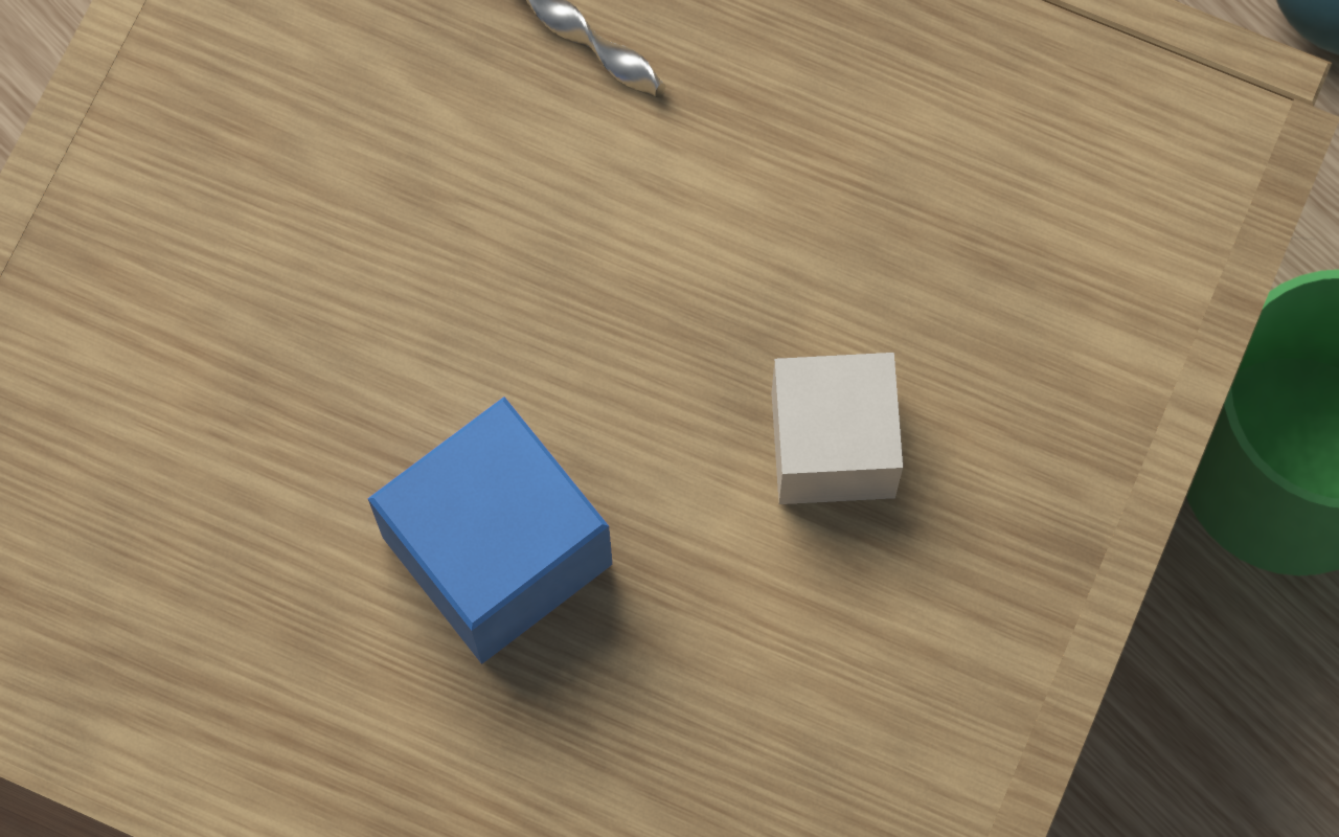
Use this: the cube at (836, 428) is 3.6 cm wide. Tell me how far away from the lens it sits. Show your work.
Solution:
True span ~ 3.6 cm (your figure)
Edge pixels: (774, 431), (899, 425)
Apparent span = sqrt((899 - 774)**2 + (431 - 425)**2) = 125 px
Focal length ~ 3170 px
Depth = focal length * true span / apparent span = 3170 * 3.6 / 125 = 91.3 cm
